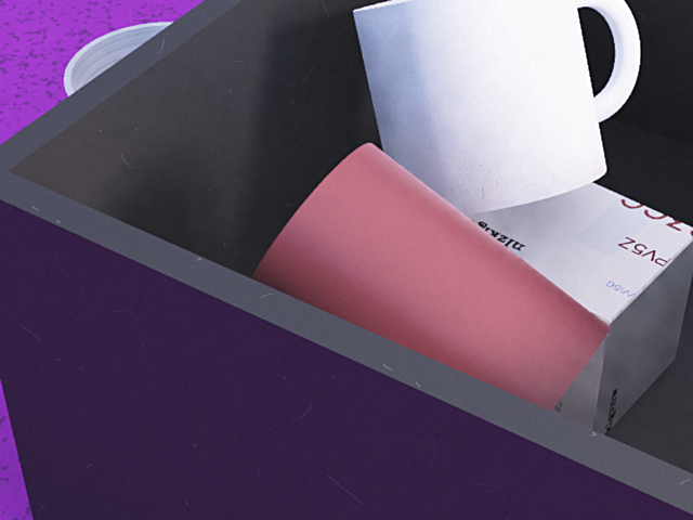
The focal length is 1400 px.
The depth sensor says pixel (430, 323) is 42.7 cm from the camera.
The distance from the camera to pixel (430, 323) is 42.7 cm.
